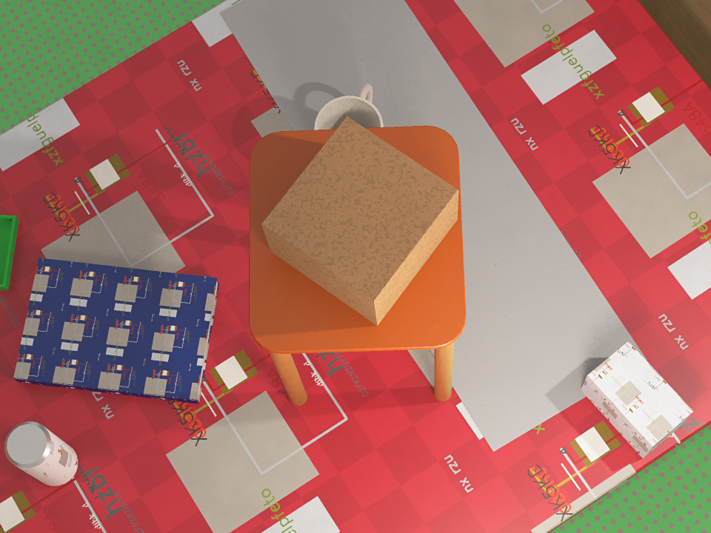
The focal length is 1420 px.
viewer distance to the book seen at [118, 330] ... 174 centimetres
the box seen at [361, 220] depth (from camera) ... 136 centimetres
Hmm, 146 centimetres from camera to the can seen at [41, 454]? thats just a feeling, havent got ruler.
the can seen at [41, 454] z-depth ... 158 centimetres
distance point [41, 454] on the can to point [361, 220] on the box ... 49 centimetres
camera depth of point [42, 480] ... 167 centimetres
